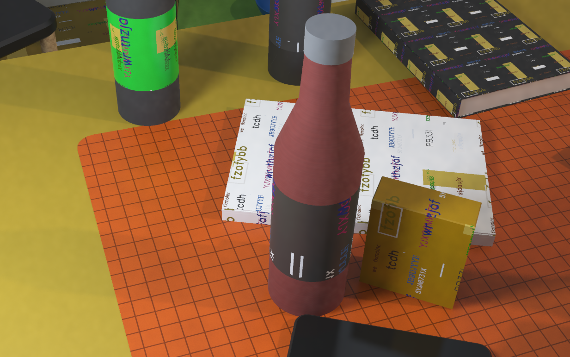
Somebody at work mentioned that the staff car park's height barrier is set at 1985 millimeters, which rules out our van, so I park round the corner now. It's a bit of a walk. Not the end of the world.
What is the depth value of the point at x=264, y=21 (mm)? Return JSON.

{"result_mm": 920}

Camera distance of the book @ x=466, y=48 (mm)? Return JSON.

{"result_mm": 849}

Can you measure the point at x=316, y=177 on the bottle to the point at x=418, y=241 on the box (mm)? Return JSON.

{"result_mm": 114}

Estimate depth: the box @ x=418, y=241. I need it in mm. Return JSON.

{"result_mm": 587}

